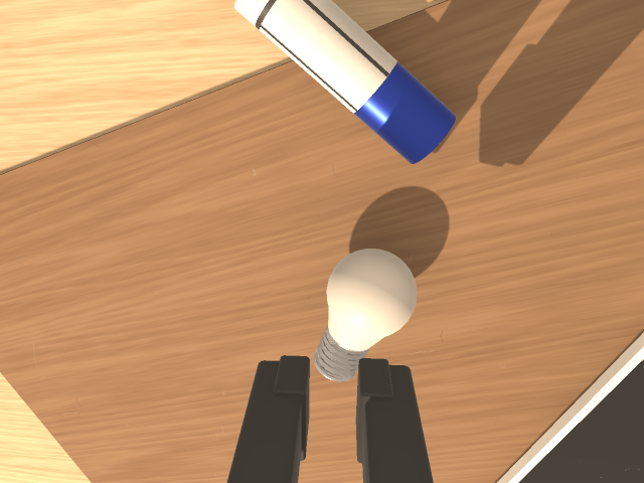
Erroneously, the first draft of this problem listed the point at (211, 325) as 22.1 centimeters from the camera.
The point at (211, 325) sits 21.9 centimeters from the camera.
